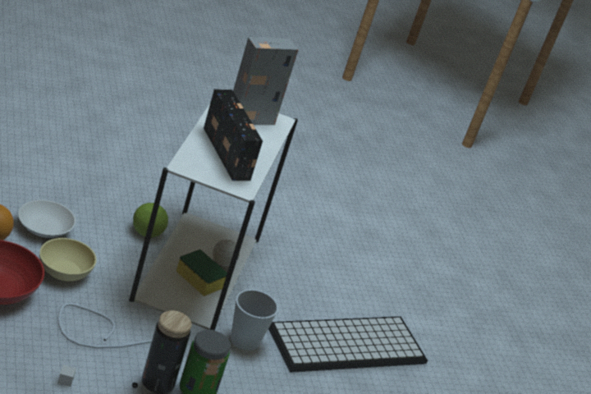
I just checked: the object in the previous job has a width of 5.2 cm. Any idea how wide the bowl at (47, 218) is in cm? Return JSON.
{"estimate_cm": 11}
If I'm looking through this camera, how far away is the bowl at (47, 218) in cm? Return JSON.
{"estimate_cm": 253}
